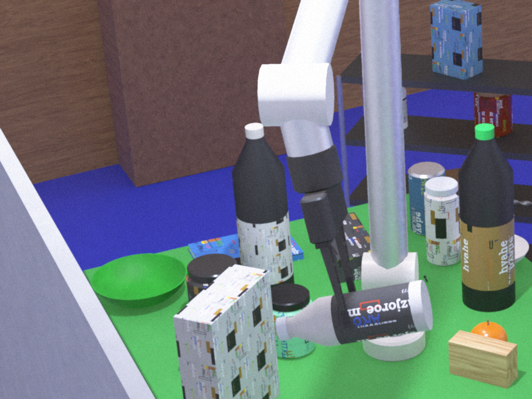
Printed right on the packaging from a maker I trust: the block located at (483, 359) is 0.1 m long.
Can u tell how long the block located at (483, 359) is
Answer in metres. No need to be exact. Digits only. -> 0.1
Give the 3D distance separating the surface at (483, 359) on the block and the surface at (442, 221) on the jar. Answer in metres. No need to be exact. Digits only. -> 0.4
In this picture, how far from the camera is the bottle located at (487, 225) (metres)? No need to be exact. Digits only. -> 2.3
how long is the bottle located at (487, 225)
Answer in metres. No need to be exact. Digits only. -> 0.3
